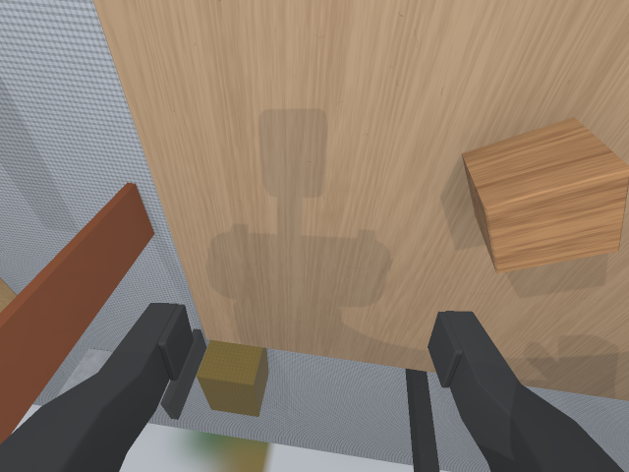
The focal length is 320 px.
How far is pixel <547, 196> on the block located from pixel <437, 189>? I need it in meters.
0.074 m
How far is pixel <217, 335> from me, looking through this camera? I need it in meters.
0.398 m
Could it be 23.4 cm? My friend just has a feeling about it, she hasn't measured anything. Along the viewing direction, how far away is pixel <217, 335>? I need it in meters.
0.398 m
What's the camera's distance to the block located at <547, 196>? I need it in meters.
0.152 m
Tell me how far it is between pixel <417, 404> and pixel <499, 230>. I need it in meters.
1.527 m
